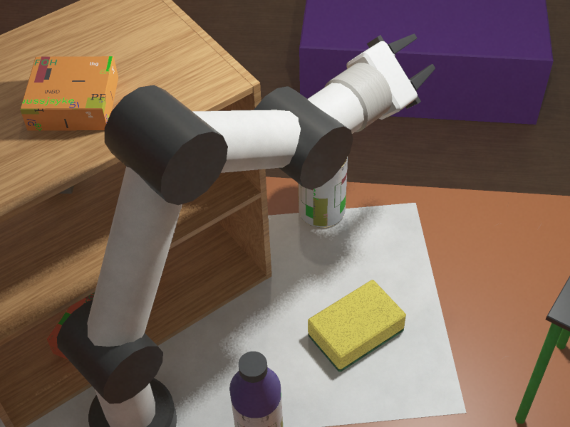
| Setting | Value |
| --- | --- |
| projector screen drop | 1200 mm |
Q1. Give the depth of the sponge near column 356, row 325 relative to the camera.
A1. 1108 mm

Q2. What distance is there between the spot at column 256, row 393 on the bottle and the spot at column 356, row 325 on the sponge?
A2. 210 mm

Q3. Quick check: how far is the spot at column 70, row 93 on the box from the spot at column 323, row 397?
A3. 474 mm

